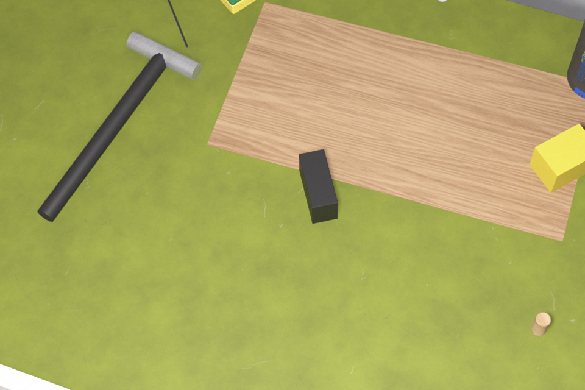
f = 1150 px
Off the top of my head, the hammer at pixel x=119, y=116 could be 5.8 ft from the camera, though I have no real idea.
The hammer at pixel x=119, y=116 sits 5.2 ft from the camera.
